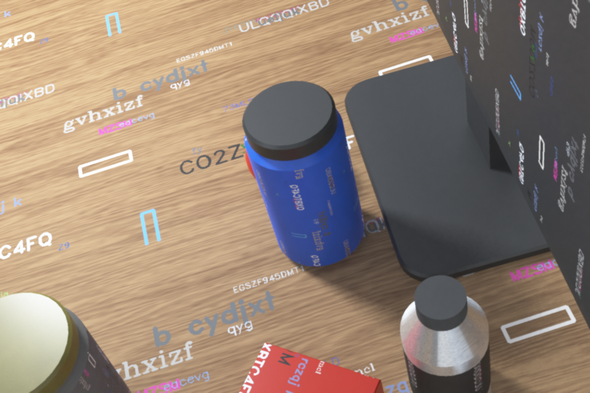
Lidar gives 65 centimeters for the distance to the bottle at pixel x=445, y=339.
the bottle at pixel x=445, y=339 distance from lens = 65 centimeters.
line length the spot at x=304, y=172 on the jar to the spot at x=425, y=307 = 16.6 centimeters.
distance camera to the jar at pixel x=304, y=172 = 74.3 centimeters.
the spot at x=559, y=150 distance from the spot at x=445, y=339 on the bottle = 16.2 centimeters.
